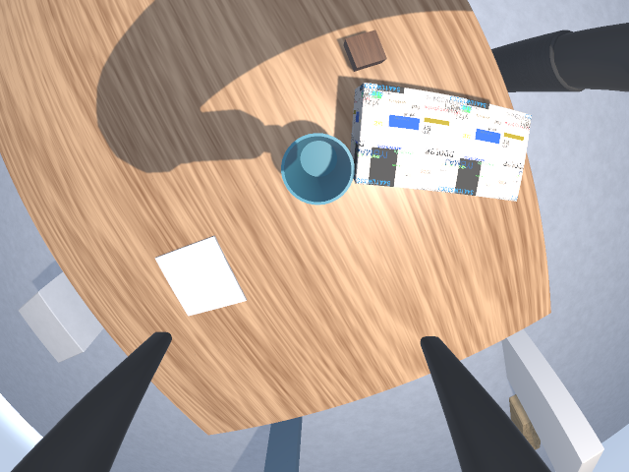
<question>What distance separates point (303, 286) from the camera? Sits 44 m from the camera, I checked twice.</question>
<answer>It looks closer to 44.5 cm, so I'd double-check that 44 m.</answer>
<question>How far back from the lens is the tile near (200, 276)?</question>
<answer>44 cm</answer>
